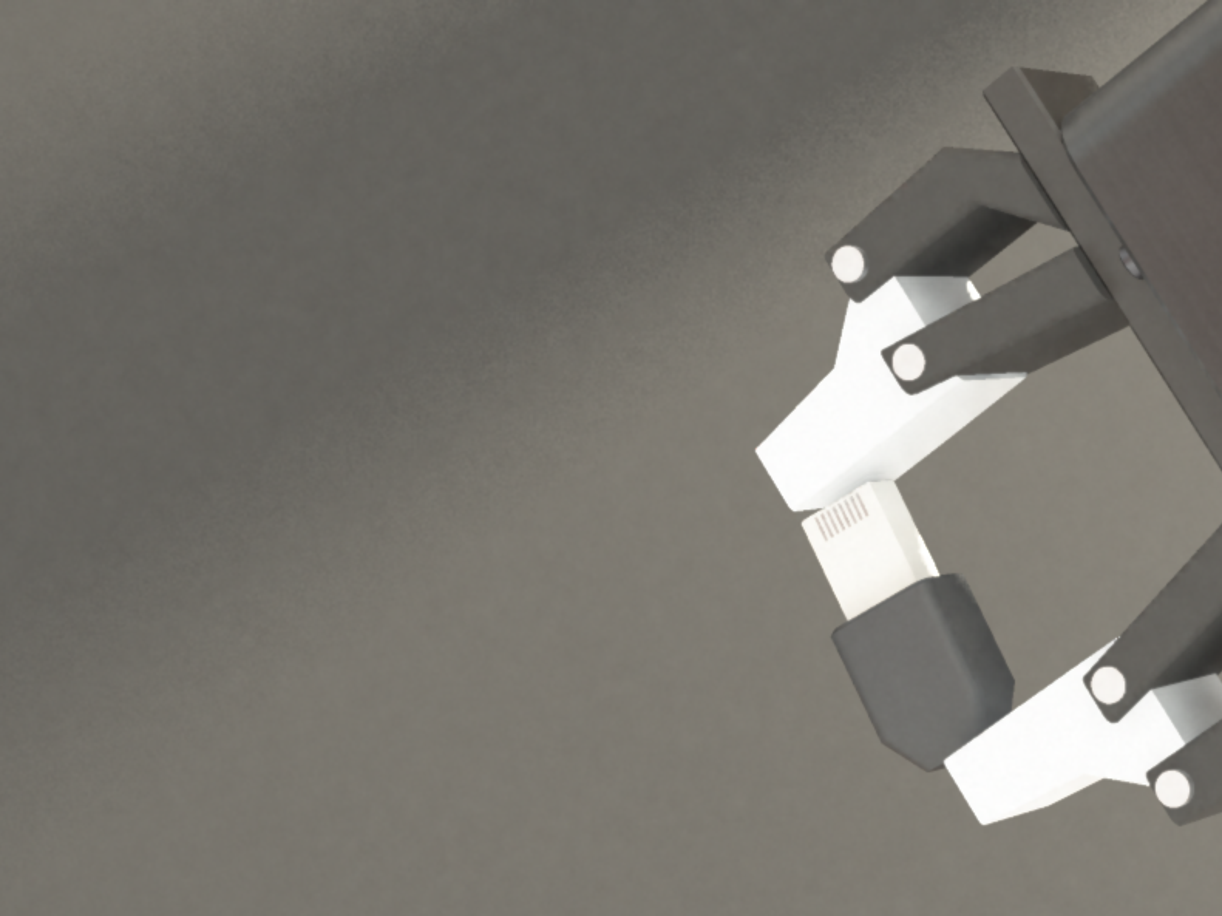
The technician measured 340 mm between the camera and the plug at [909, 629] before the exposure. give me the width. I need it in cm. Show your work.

Distance = 34.0 cm (given)
Opposite edges: (841, 656), (972, 593)
Size in pixels = sqrt((972 - 841)^2 + (656 - 593)^2) = 145 px
Focal length: about 3490 px
True size = distance * size in pixels / focal length = 34.0 * 145 / 3490 = 1.4 cm
